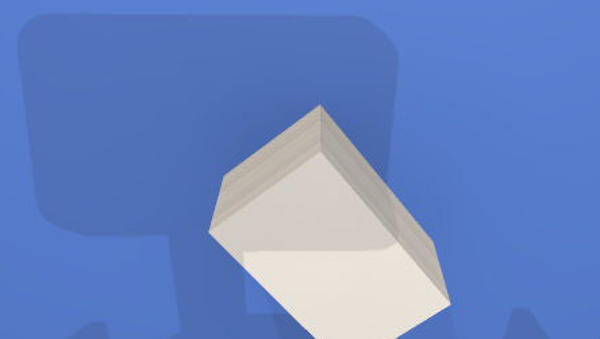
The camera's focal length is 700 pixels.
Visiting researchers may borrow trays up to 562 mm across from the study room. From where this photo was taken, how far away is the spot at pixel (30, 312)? Close to 177 mm.
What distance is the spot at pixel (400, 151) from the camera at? It's about 157 mm away.
